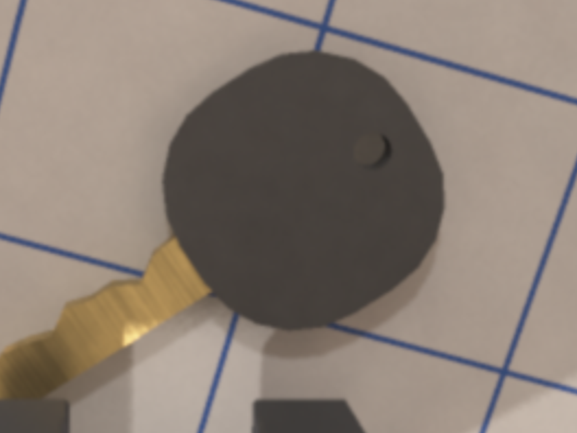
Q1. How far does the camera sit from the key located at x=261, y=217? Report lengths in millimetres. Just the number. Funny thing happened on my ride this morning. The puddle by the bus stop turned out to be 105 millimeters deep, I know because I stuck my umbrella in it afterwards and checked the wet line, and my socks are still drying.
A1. 97

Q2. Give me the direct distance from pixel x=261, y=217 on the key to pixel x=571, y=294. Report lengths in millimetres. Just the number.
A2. 36

